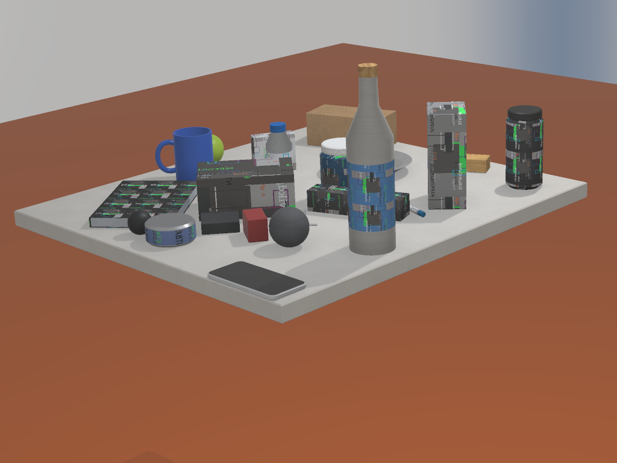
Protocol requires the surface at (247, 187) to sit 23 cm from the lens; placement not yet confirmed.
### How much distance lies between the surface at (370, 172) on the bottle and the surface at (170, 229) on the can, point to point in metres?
around 0.35 m

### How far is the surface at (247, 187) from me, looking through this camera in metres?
around 2.31 m

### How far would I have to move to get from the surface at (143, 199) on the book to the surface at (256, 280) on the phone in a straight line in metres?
around 0.46 m

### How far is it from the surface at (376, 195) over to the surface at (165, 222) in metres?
around 0.37 m

